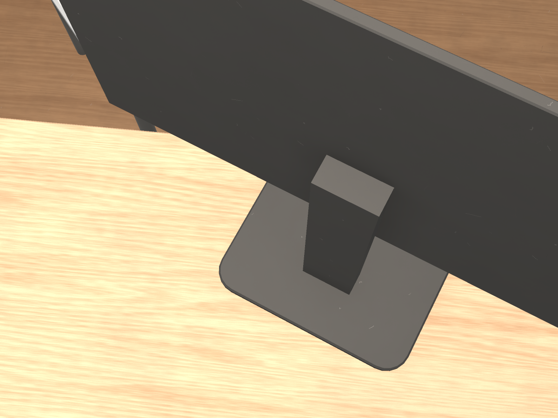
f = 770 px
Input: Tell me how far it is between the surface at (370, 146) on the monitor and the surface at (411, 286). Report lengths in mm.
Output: 325 millimetres
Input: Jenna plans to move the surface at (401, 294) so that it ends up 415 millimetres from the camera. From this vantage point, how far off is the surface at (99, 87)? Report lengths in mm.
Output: 1750 millimetres
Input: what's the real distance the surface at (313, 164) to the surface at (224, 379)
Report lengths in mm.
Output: 294 millimetres
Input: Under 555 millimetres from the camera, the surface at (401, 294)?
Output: no
